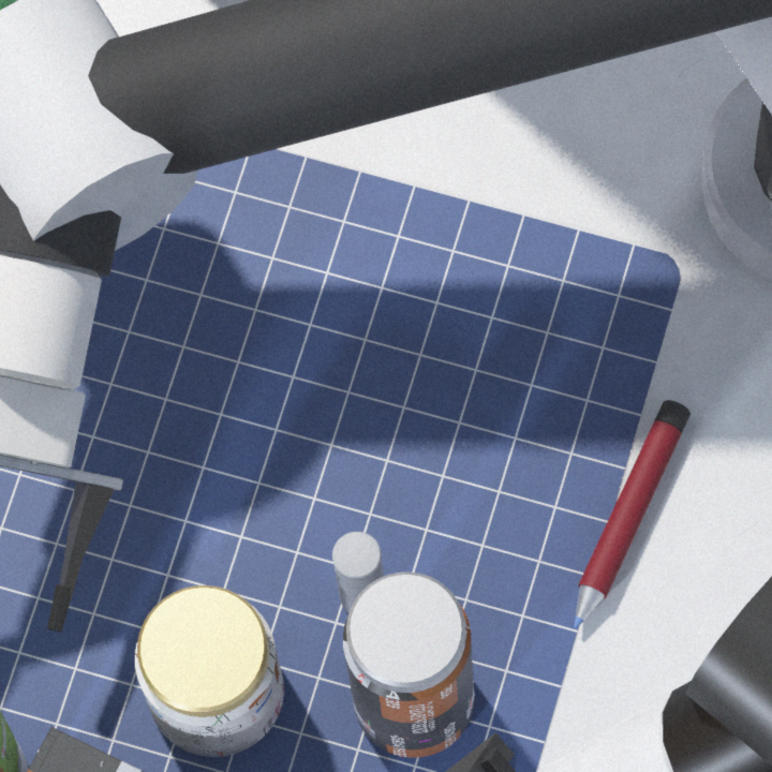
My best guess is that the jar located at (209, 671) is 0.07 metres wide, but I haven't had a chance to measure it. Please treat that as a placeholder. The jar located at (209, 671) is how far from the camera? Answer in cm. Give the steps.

Physical size ≈ 7.2 cm
Edge pixels: (142, 687), (277, 654)
Size in the image = sqrt((277 - 142)^2 + (687 - 654)^2) = 139 px
Focal length ≈ 3810 px
Distance from the camera = focal length * physical size / size in the image = 3810 * 7.2 / 139 = 197.4 cm
